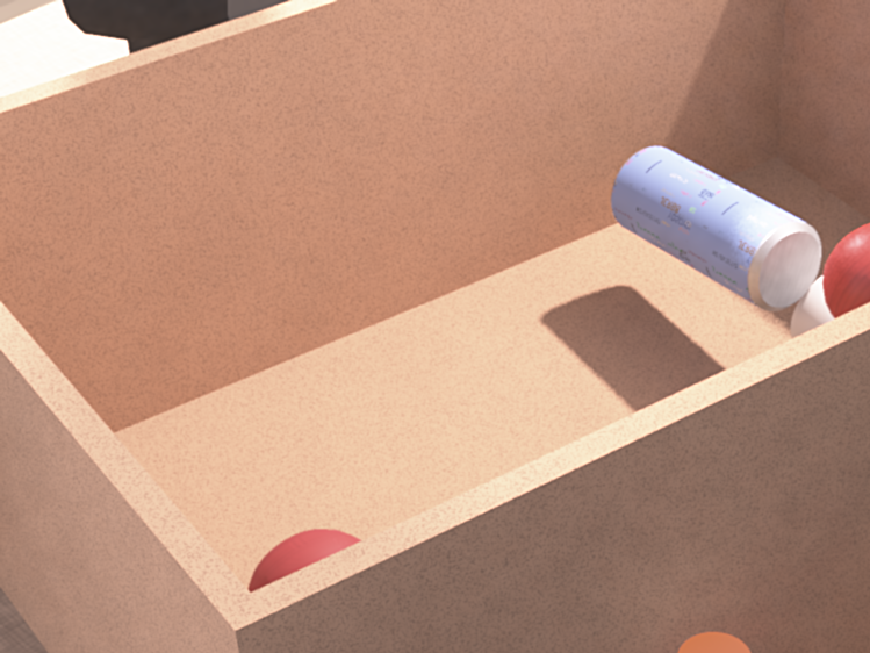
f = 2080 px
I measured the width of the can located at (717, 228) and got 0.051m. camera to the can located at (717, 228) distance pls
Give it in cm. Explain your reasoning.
Actual size = 5.1 cm (from the question)
Endpoints: (693, 267), (737, 187)
Size in the image = sqrt((737 - 693)**2 + (267 - 187)**2) = 91 px
Distance = focal length * actual size / size in the image = 2080 * 5.1 / 91 = 116.6 cm
